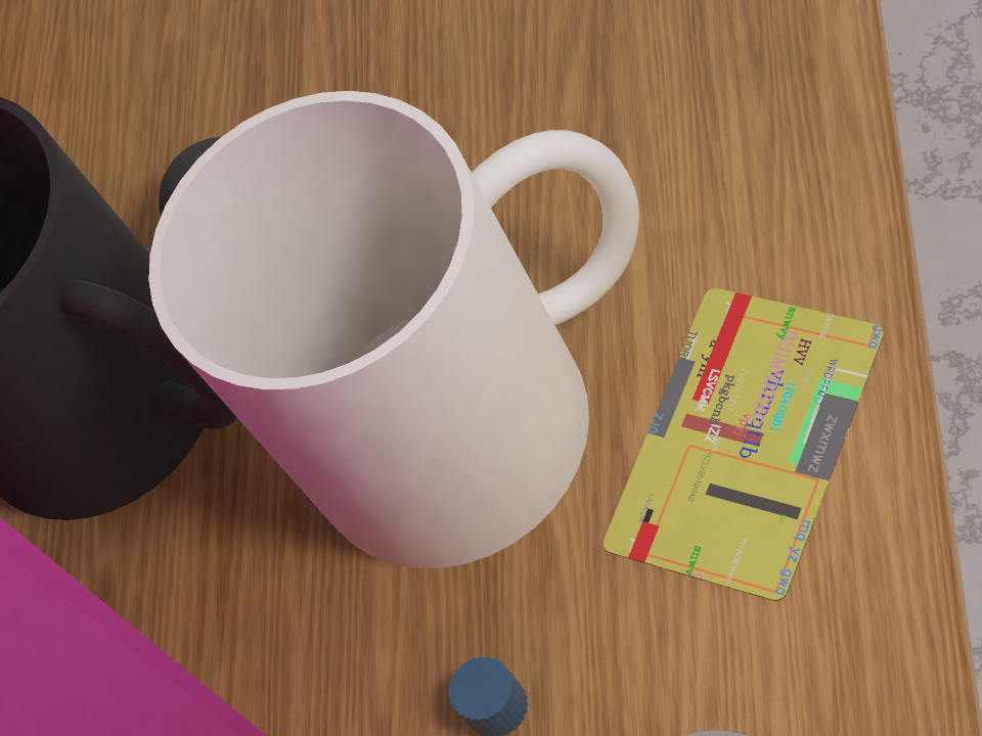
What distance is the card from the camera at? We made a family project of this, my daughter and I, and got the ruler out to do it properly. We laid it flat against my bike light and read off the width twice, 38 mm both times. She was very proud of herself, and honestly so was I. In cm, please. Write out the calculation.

Real span ≈ 5.4 cm
Endpoints: (659, 407), (832, 472)
Span in the image = √((832 - 659)² + (472 - 407)²) = 185 px
Focal length ≈ 2080 px
Distance = focal length × real span / span in the image = 2080 × 5.4 / 185 = 60.7 cm
